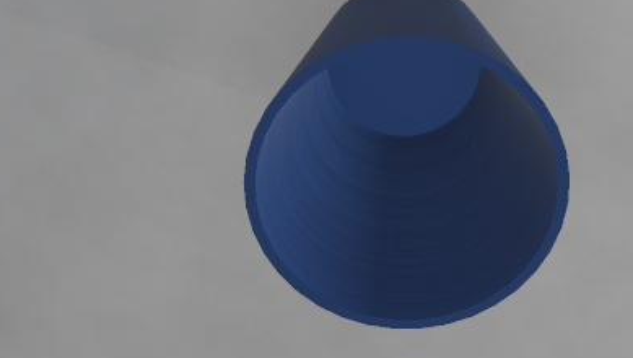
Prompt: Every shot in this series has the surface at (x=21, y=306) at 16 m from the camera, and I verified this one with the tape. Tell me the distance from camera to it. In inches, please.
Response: Roughly 16.3 in. The 16 m figure must have the wrong number or unit.

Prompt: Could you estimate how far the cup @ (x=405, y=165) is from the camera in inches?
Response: ~13.7 in

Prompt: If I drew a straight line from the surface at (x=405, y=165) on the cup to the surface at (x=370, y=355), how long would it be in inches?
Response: ~3.9 in

